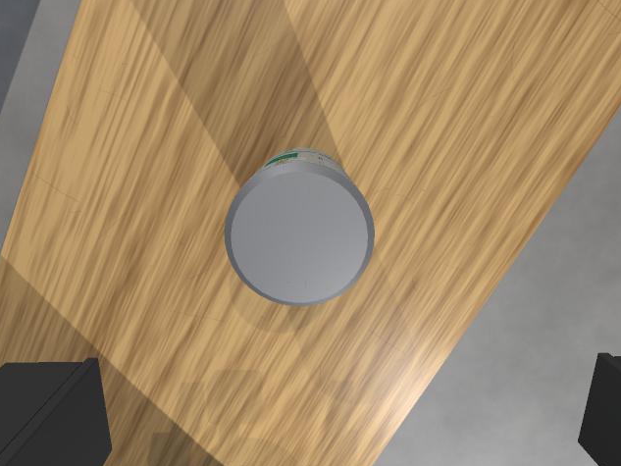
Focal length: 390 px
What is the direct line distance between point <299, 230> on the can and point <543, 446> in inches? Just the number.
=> 13.5
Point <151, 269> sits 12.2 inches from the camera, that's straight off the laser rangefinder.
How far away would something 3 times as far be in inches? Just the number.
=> 36.6
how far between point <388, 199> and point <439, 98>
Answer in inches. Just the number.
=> 3.1
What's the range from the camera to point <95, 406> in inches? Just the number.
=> 2.8
